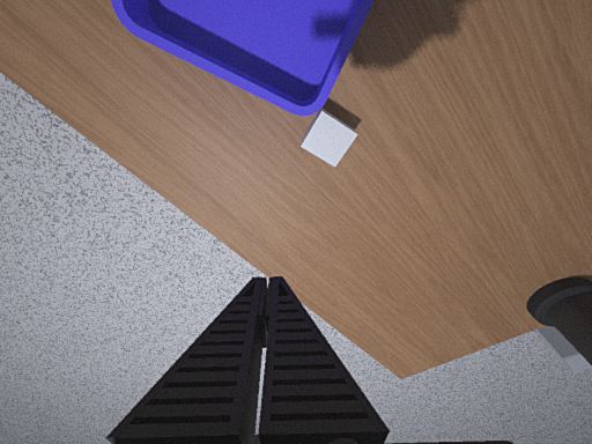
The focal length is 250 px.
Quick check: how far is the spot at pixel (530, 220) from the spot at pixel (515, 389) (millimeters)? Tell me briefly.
Around 2149 millimeters, point to point.
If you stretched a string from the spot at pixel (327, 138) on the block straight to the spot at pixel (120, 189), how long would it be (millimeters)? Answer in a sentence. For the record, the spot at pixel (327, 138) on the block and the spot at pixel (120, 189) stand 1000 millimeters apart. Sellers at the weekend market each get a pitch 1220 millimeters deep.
I get 1000 millimeters.
